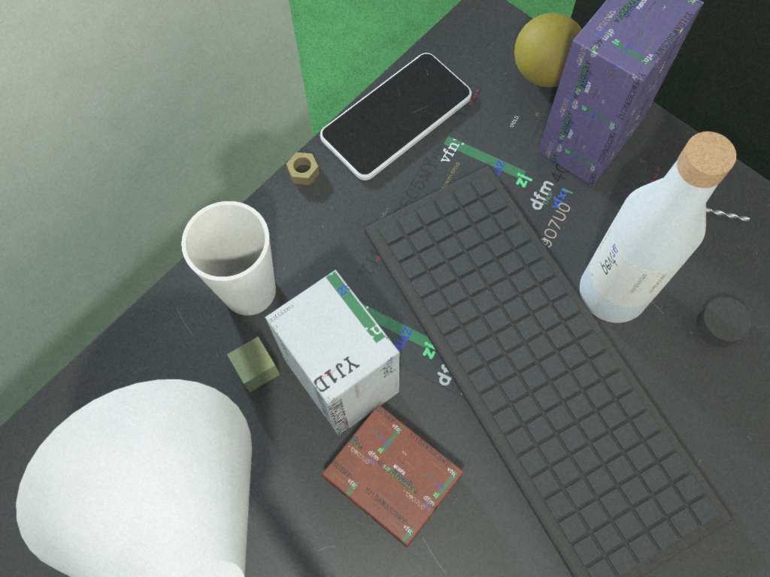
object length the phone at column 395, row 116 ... 14.1 cm
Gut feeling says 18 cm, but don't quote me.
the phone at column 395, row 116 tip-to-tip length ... 14.1 cm
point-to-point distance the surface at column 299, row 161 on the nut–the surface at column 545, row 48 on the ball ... 24.5 cm
